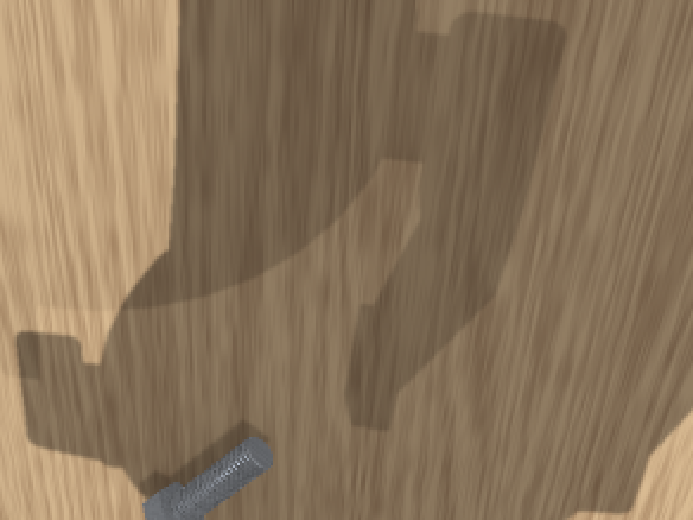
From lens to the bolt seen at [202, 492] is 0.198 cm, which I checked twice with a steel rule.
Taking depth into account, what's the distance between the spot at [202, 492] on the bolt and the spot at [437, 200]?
0.082 metres.
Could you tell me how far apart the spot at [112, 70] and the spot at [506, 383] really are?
0.097 metres.
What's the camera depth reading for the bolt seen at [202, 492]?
About 0.198 metres, going by the photo. Is 0.198 cm a typo?
